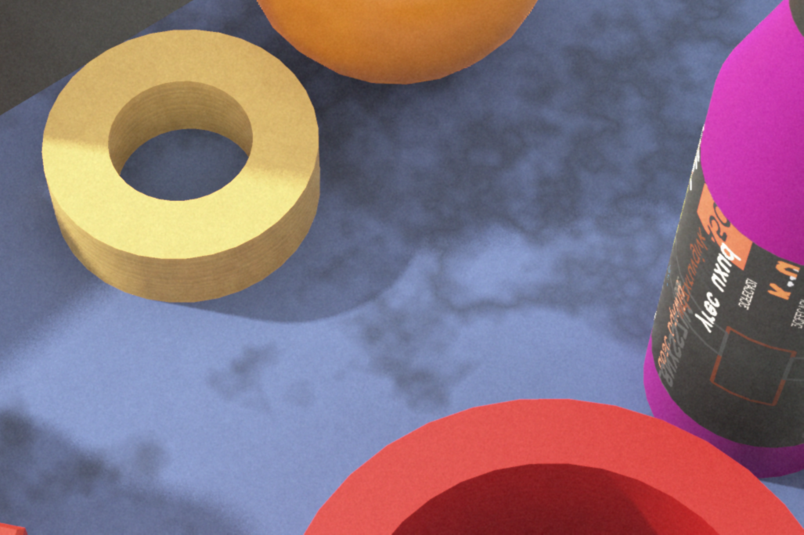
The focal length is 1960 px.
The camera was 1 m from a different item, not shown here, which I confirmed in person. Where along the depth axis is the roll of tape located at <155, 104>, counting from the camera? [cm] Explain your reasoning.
Real span: about 6.0 cm
Endpoints: (44, 171), (319, 160)
Span in the image = sqrt((319 - 44)^2 + (171 - 160)^2) = 275 px
Distance = focal length * real span / span in the image = 1960 * 6.0 / 275 = 42.8 cm
